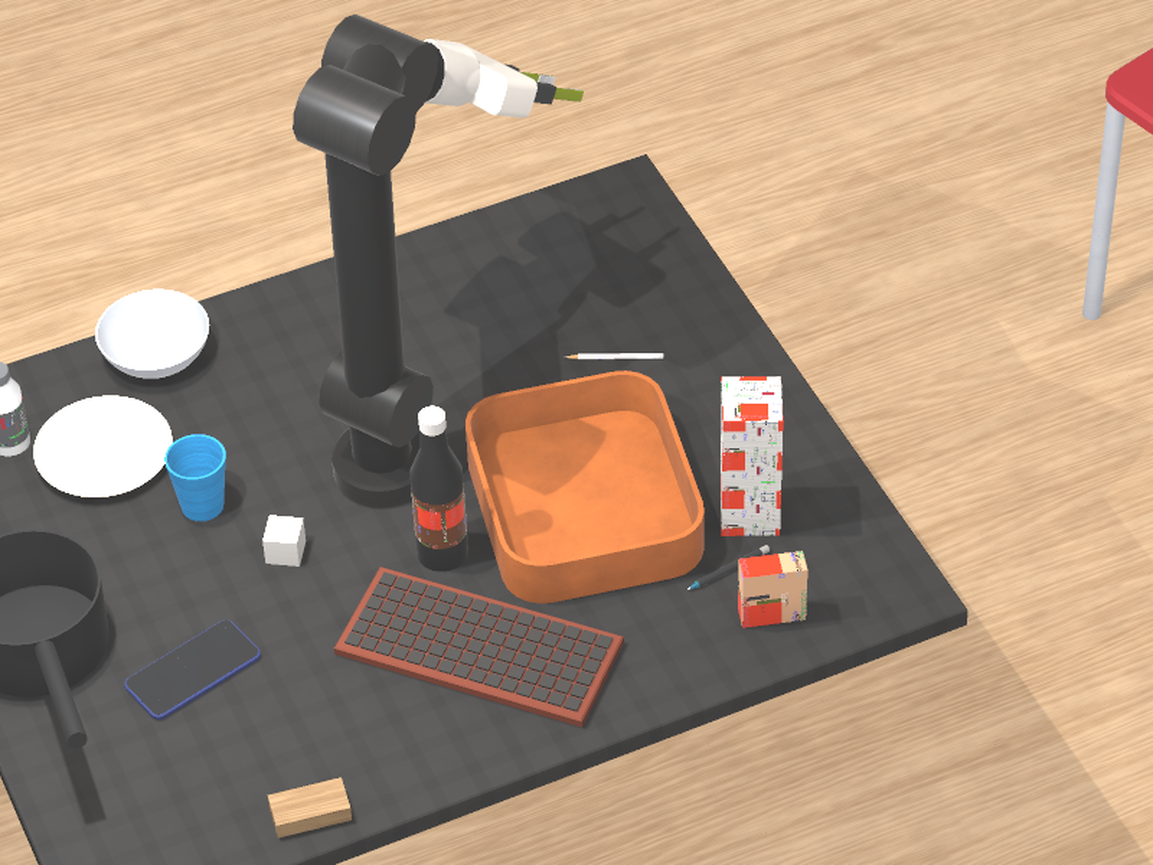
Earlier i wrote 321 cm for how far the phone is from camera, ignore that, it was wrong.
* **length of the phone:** 14 cm
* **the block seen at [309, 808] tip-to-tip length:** 8 cm
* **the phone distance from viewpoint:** 387 cm
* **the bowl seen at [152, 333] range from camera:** 424 cm
